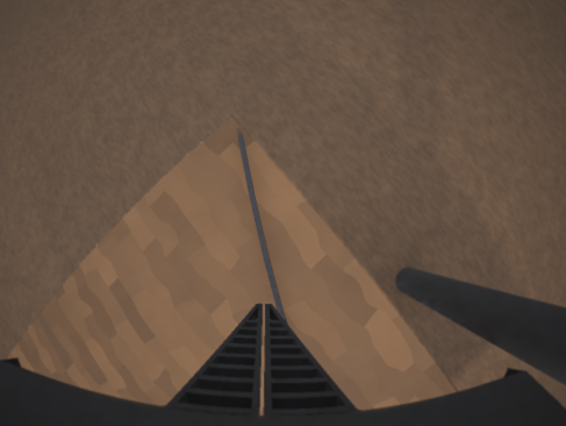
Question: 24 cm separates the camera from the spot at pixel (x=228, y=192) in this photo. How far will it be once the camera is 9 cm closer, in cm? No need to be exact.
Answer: 15 cm

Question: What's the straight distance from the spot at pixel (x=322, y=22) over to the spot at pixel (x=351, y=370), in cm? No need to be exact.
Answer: 124 cm

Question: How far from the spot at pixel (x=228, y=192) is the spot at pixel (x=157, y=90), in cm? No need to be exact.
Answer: 108 cm

